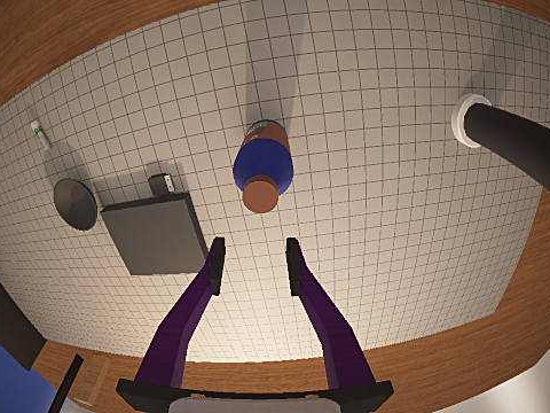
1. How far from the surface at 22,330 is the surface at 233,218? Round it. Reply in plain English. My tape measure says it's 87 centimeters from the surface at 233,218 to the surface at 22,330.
That's given as 87 centimeters.
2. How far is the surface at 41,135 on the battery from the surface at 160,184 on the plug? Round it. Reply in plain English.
23 centimeters
